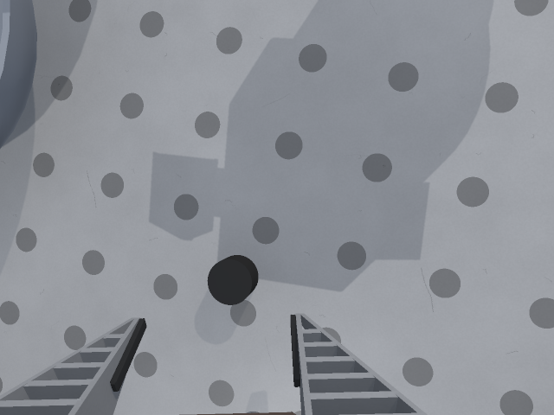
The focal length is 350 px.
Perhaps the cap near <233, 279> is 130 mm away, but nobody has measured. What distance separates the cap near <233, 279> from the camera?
Its depth is about 146 mm.
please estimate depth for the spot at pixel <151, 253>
Maybe 166 mm.
